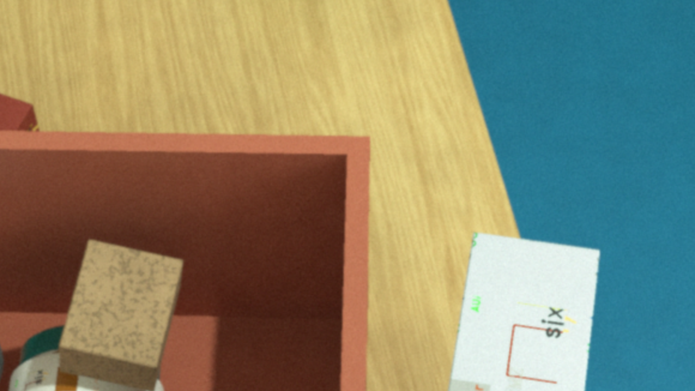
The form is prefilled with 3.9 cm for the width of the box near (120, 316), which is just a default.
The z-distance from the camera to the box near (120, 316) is 86.7 cm.
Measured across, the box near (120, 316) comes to 5.2 cm.
